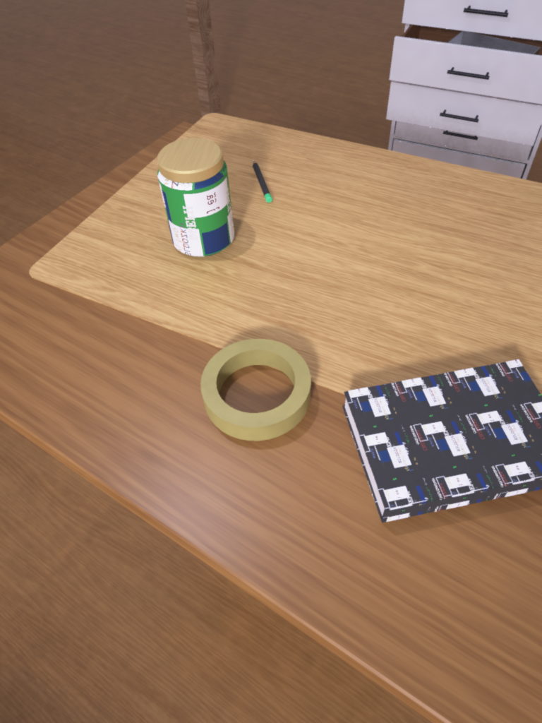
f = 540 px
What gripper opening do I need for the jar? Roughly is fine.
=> 8 centimeters
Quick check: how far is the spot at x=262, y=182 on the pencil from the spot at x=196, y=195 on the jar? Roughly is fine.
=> 18 centimeters
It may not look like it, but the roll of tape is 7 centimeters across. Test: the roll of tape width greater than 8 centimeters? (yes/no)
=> No
